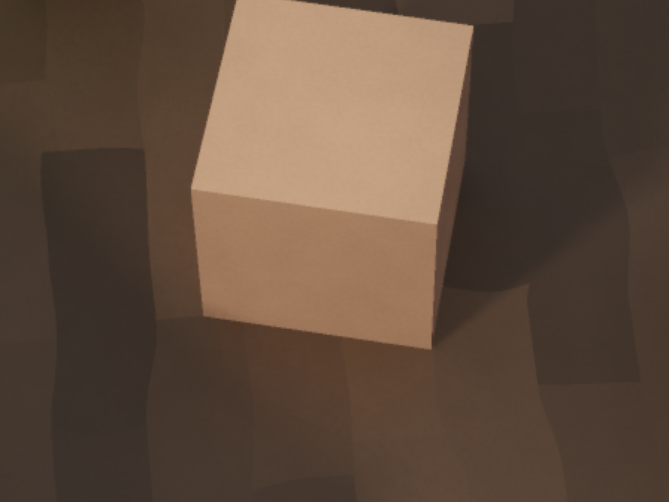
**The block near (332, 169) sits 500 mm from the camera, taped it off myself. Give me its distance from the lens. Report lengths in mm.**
500 mm

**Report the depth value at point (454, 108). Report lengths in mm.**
507 mm

